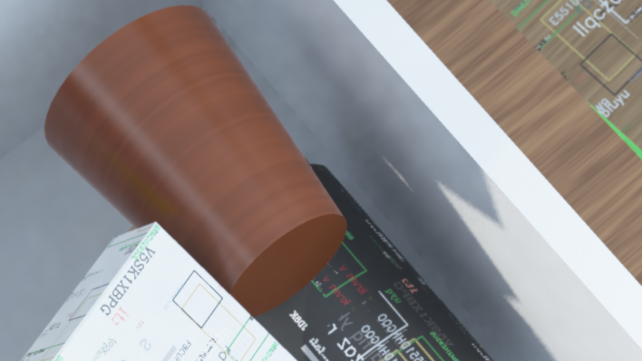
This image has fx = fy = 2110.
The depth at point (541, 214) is 62 centimeters.
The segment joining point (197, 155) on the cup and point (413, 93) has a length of 7 centimeters.
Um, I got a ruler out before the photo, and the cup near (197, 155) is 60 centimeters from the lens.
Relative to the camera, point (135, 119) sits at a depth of 61 centimeters.
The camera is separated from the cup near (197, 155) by 60 centimeters.
